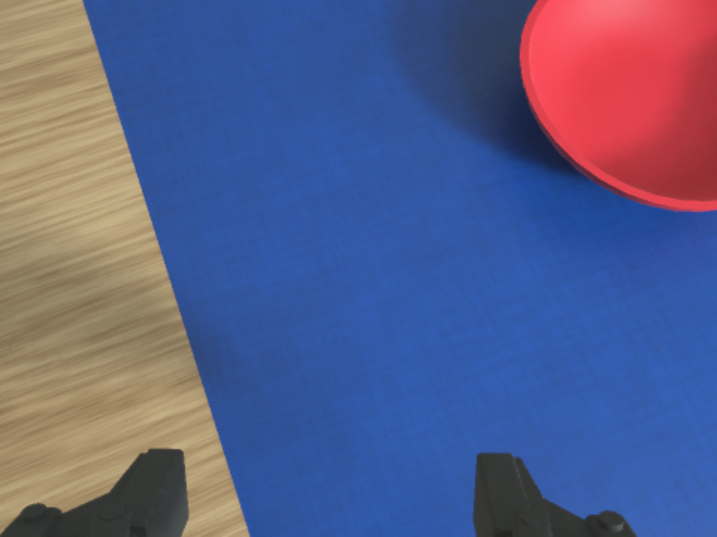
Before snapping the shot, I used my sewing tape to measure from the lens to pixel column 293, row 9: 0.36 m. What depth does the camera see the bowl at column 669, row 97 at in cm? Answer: 35.2 cm from the camera.
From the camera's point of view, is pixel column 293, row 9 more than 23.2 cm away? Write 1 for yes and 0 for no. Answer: 1
